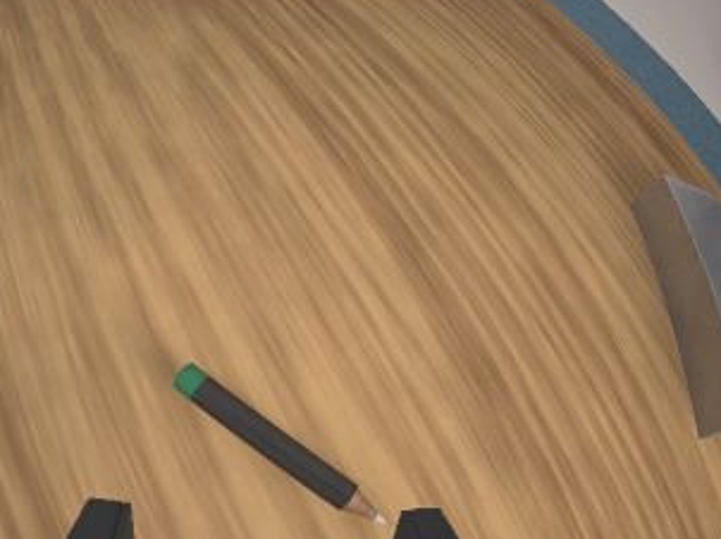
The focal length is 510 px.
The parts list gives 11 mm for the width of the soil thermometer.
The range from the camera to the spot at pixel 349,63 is 361 mm.
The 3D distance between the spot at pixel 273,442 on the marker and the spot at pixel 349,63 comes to 281 mm.
